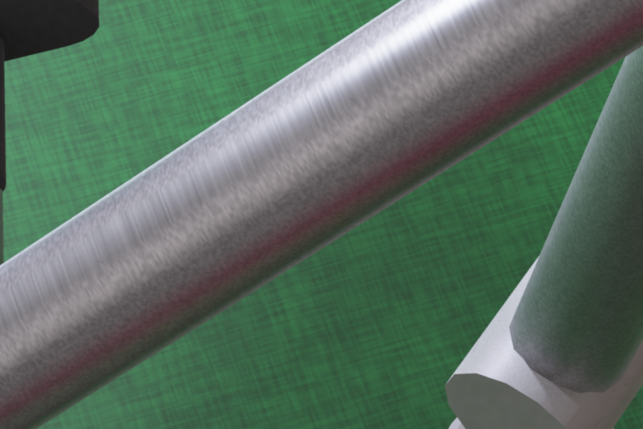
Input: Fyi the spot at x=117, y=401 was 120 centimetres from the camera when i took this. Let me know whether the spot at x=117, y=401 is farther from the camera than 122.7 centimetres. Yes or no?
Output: No.
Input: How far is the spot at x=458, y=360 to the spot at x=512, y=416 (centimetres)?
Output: I get 16.6 centimetres.
